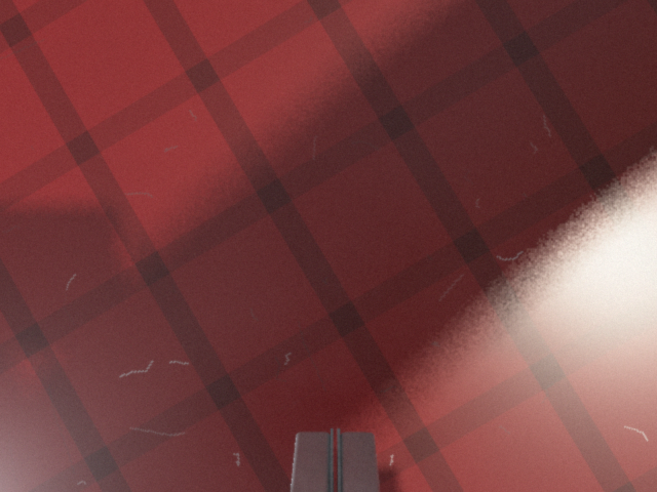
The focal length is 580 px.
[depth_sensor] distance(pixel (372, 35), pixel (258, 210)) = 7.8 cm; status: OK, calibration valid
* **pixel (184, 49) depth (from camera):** 21.9 cm
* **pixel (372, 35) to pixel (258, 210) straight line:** 7.8 cm
